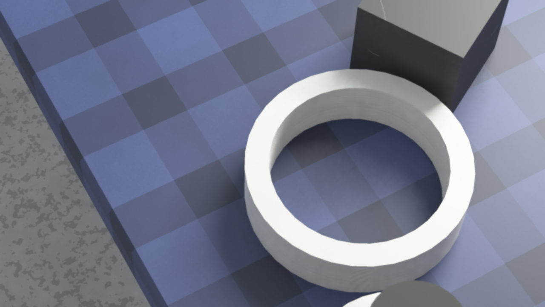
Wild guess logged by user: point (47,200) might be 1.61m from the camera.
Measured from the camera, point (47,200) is 1.51m away.
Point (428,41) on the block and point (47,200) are 1.07m apart.
